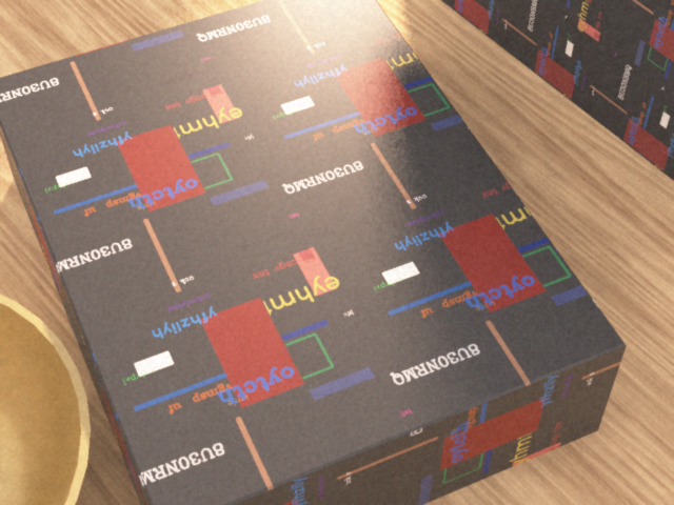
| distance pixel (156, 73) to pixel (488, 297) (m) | 0.167 |
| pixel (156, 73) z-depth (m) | 0.49 |
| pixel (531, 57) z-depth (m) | 0.569 |
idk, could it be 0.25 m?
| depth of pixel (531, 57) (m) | 0.569 |
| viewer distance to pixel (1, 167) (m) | 0.537 |
